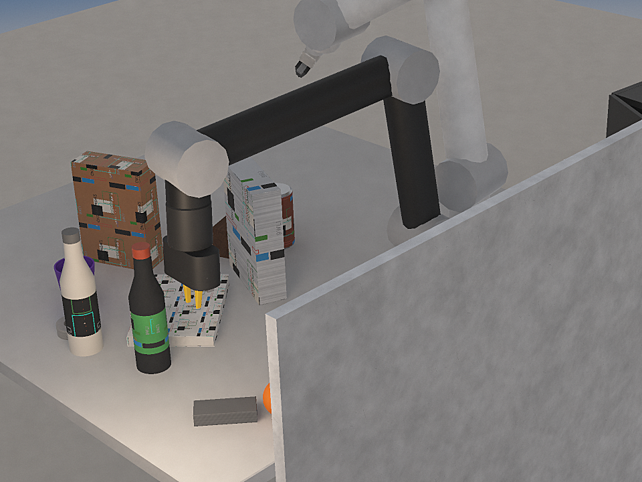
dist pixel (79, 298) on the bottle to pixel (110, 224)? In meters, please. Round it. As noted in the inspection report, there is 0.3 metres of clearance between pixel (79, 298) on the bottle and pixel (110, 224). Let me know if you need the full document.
0.3 metres
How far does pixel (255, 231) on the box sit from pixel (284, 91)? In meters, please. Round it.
roughly 3.4 metres
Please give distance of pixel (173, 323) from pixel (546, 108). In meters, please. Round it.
roughly 3.3 metres
